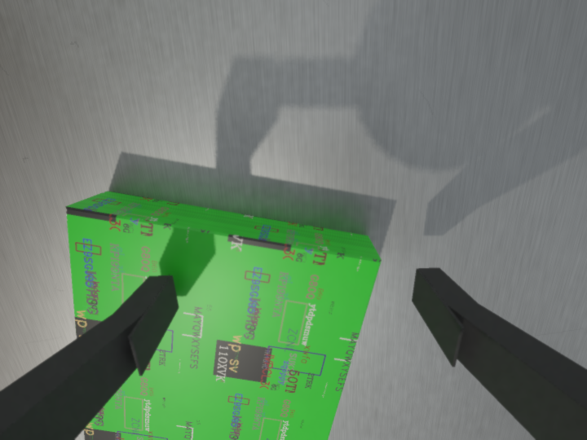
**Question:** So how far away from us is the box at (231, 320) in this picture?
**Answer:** Somewhere near 129 mm.

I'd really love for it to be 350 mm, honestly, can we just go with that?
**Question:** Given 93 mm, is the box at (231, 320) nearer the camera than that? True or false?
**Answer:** False.

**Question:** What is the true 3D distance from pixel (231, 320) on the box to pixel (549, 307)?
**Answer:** I'd say 160 mm.

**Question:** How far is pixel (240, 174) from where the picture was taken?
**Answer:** Approximately 136 mm.

